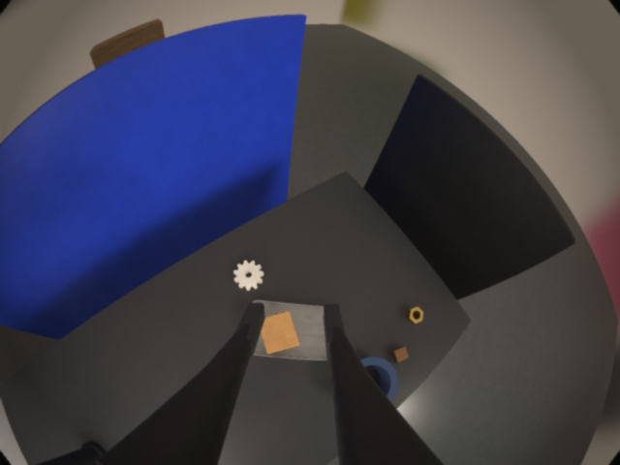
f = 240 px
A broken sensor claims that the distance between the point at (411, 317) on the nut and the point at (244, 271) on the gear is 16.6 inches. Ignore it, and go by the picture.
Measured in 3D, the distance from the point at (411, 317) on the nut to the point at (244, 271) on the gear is 13.8 inches.
